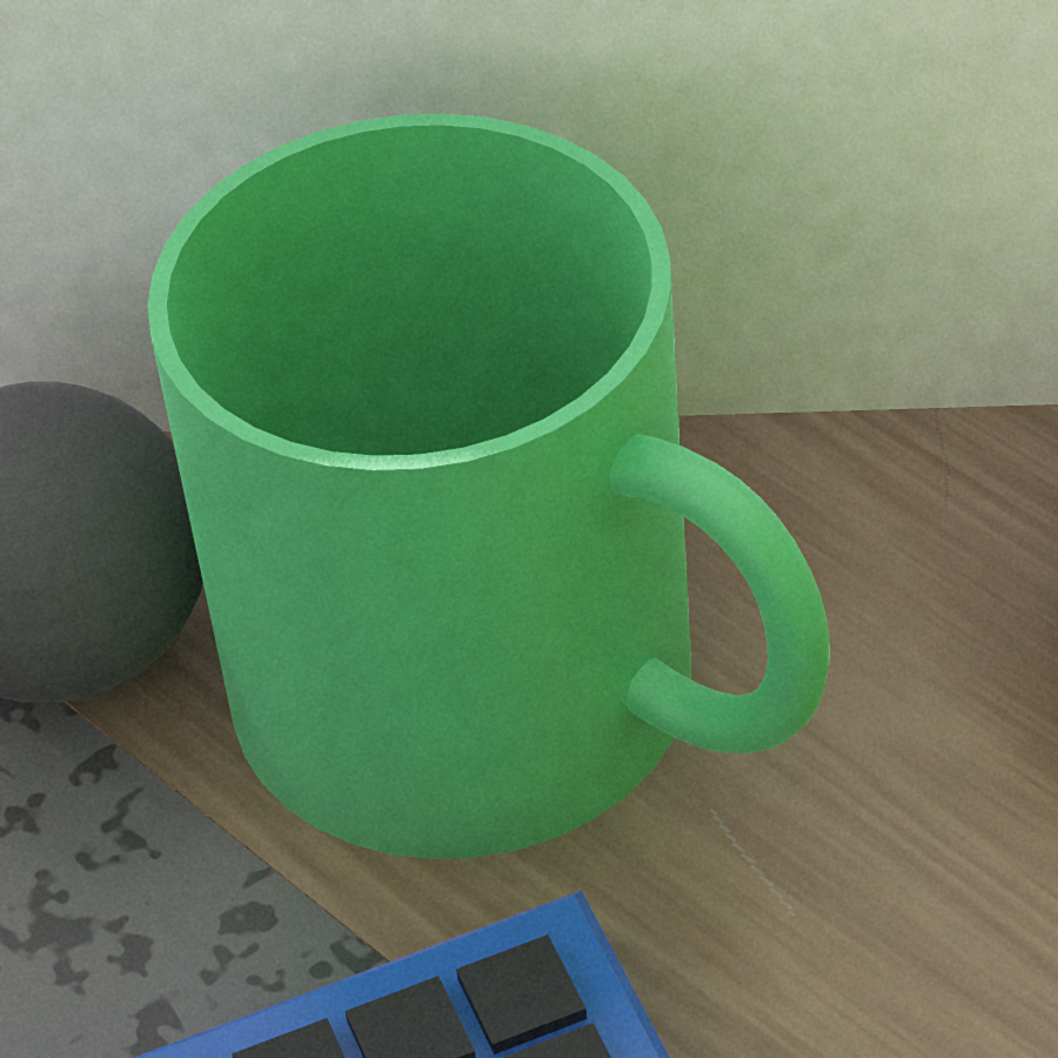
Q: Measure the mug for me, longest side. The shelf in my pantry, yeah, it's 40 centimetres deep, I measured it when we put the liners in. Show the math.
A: Distance from the camera ≈ 55.8 cm
Endpoints: (311, 134), (592, 820)
Size in pixels = sqrt((592 - 311)^2 + (820 - 134)^2) = 741 px
Focal length ≈ 3290 px
Physical size = distance from the camera * size in pixels / focal length = 55.8 * 741 / 3290 = 12.6 cm
